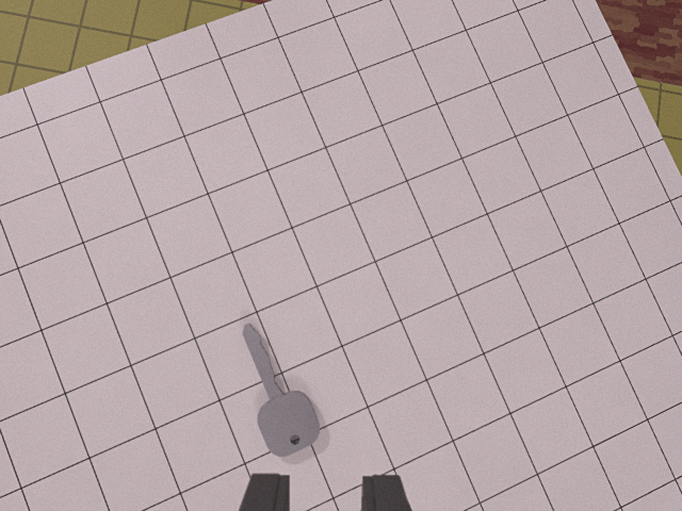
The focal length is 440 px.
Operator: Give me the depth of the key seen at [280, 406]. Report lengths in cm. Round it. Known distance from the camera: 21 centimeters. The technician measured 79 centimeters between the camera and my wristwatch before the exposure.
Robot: 21 centimeters
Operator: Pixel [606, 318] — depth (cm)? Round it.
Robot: 23 centimeters
